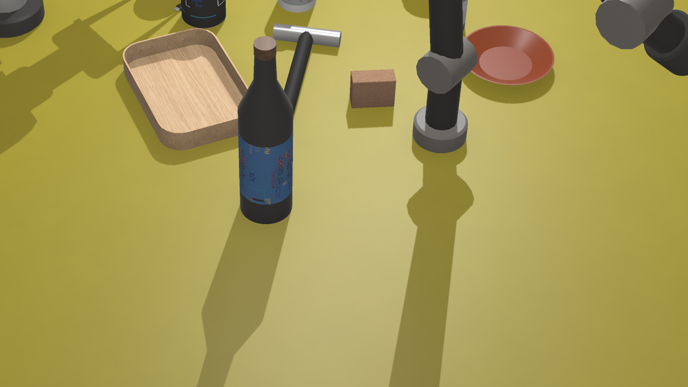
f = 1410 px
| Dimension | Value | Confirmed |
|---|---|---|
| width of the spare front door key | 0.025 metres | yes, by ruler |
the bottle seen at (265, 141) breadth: 0.07 metres
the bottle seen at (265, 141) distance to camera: 1.92 metres
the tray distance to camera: 2.24 metres
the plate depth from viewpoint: 2.32 metres
